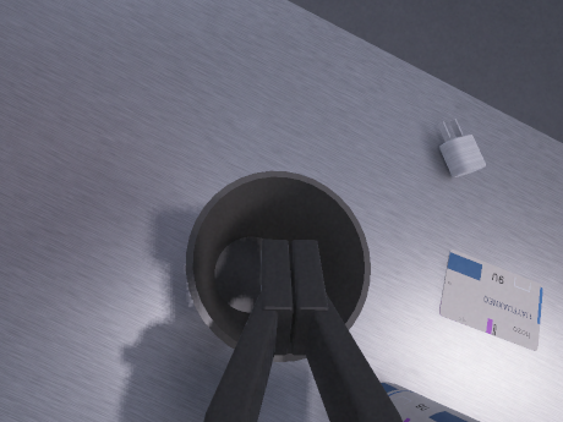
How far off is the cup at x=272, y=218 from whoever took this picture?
21cm.
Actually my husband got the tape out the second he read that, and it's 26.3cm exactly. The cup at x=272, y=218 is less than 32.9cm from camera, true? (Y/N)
Y.
